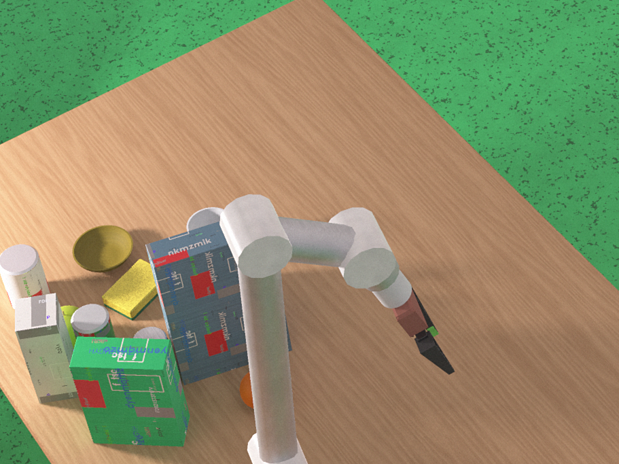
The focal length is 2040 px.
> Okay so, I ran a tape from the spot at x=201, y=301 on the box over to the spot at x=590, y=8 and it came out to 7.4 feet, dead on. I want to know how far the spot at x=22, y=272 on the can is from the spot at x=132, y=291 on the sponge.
I get 0.6 feet.
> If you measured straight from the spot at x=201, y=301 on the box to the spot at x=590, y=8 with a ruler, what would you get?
7.4 feet
